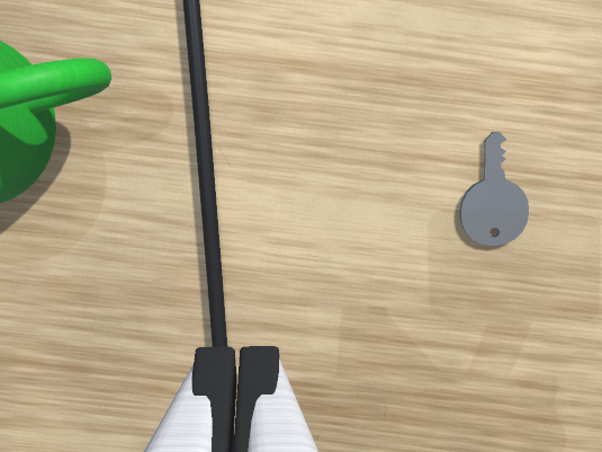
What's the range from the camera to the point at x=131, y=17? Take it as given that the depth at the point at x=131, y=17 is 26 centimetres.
26 centimetres.
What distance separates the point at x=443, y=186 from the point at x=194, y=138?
Approx. 10 centimetres.
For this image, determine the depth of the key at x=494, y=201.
Approx. 27 centimetres.
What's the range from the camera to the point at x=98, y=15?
Approx. 26 centimetres.
